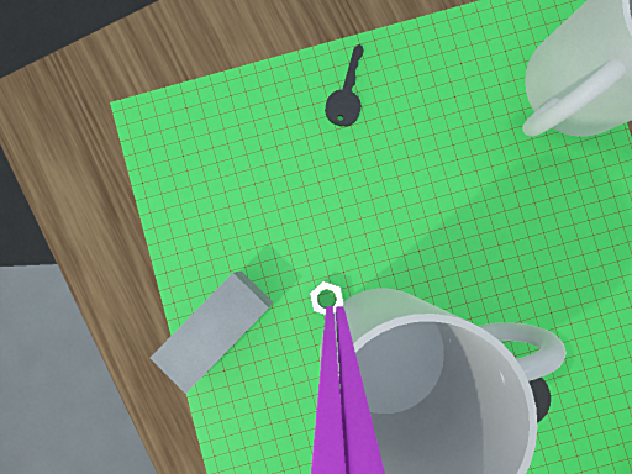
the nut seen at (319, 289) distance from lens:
26.3 centimetres
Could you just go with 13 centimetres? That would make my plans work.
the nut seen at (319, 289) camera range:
26.3 centimetres
